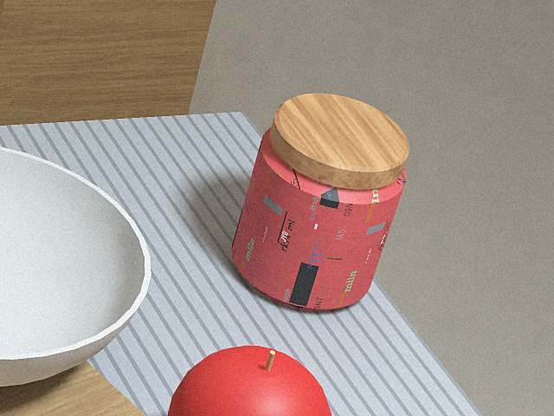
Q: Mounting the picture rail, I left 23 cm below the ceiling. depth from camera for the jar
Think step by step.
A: Actual span ≈ 11.8 cm
Endpoints: (285, 304), (353, 100)
Apparent span = sqrt((353 - 285)^2 + (304 - 100)^2) = 215 px
Focal length ≈ 1720 px
Depth = focal length * actual span / apparent span = 1720 * 11.8 / 215 = 94.4 cm
